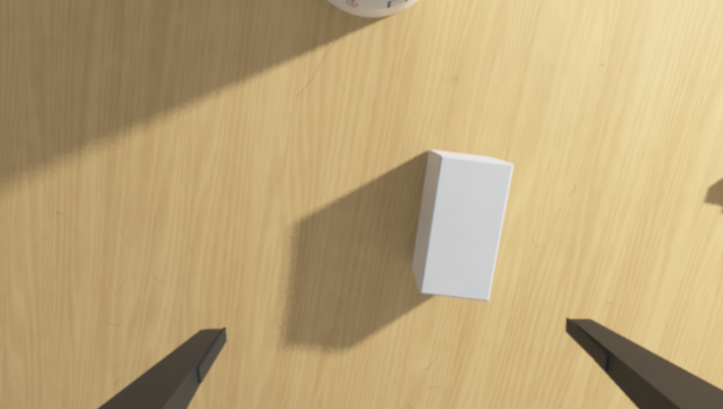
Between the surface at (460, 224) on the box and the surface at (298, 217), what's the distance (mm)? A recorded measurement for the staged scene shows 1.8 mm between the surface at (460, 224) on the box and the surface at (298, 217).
Roughly 84 mm. The 1.8 mm figure must have the wrong number or unit.
